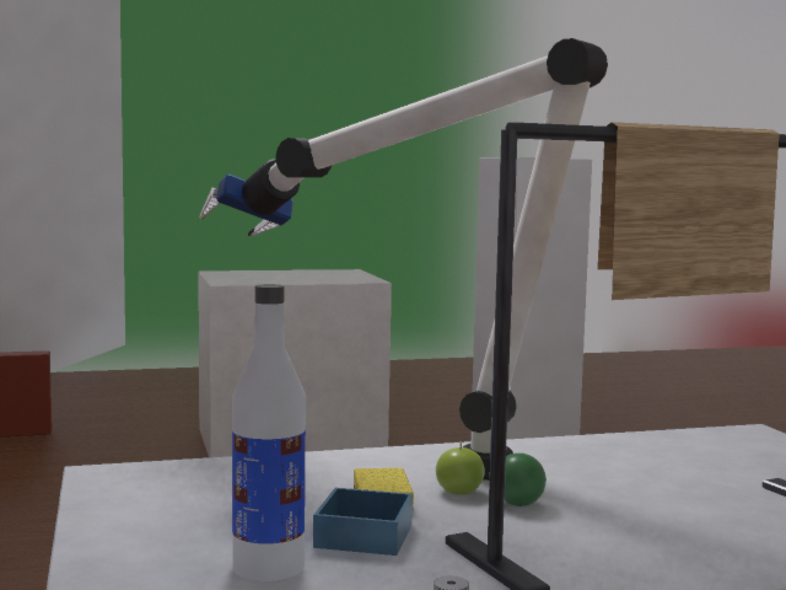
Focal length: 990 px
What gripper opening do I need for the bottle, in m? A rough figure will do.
0.07
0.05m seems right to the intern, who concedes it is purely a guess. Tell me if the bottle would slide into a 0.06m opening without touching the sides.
No.
